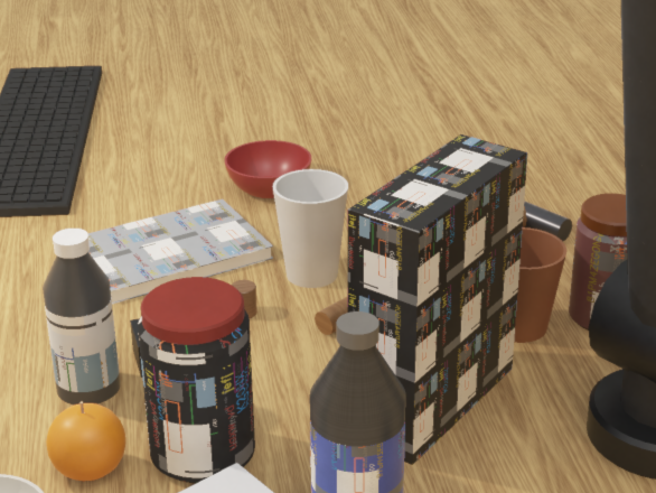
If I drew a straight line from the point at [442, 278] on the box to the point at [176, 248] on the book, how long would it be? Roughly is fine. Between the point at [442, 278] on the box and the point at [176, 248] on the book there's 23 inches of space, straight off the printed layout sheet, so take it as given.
23 inches
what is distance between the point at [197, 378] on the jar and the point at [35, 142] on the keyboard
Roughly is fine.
37 inches
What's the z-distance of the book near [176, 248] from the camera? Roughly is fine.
74 inches
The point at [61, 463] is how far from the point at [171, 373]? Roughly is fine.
7 inches
